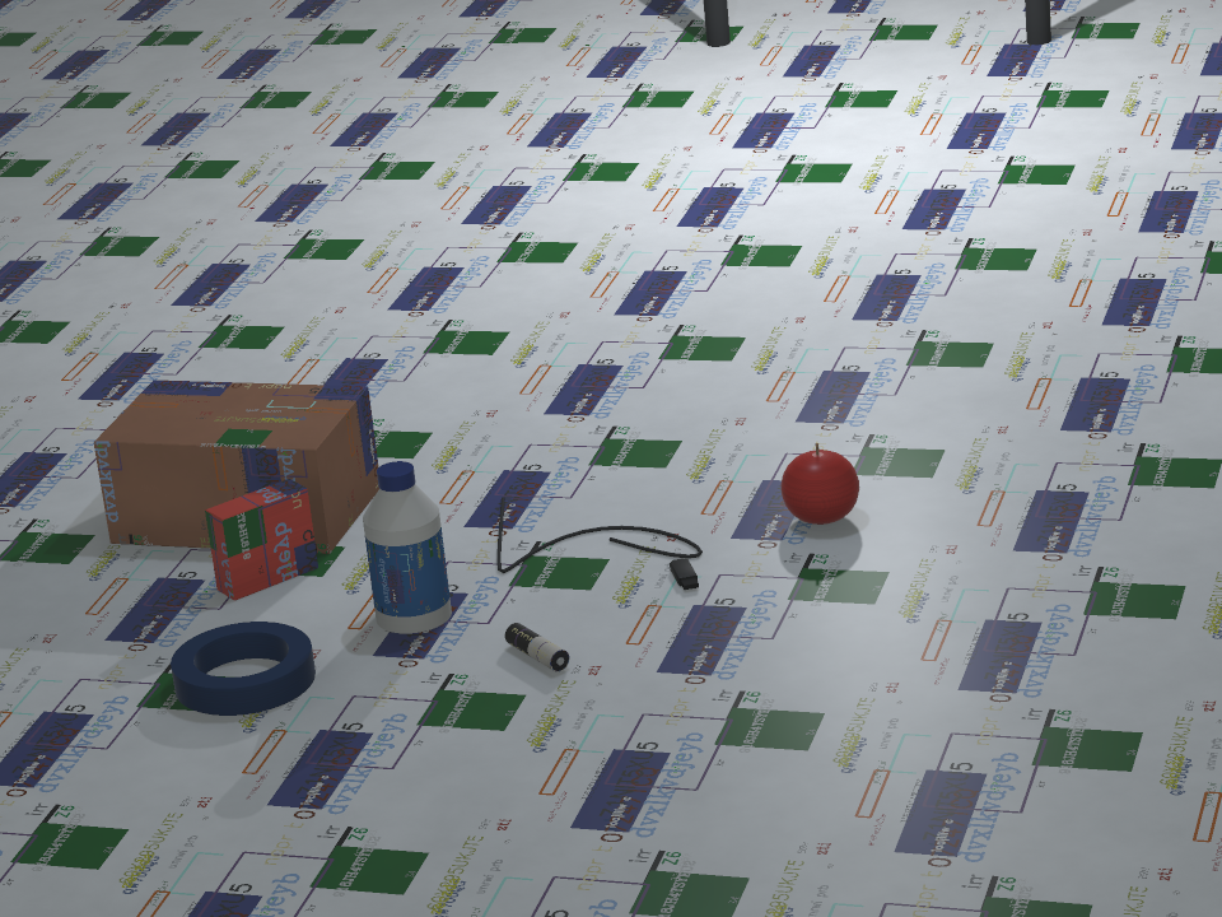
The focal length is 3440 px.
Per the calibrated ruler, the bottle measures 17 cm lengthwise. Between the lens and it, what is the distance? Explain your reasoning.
Real size ≈ 17.0 cm (from the question)
Edges: (394, 461), (415, 632)
Size in the image = √((415 − 394)² + (632 − 461)²) = 172 px
Distance from the camera = focal length × real size / size in the image = 3440 × 17.0 / 172 = 340.0 cm
